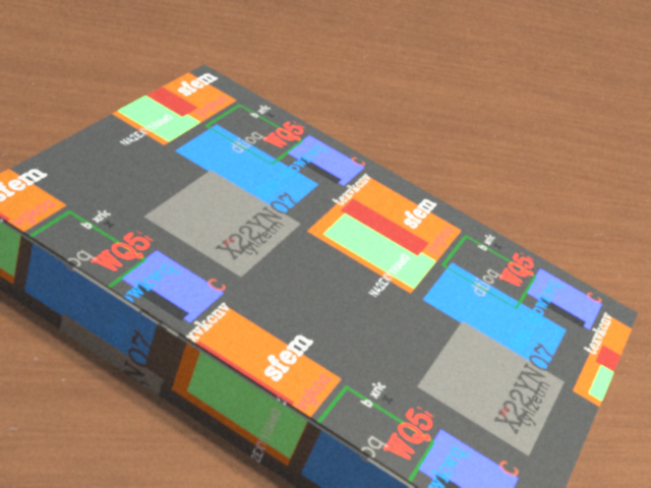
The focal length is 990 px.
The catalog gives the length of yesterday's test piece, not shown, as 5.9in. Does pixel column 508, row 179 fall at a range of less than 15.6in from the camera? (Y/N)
N

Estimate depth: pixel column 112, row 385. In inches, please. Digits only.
11.8

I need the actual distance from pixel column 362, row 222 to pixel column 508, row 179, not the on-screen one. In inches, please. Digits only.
5.4

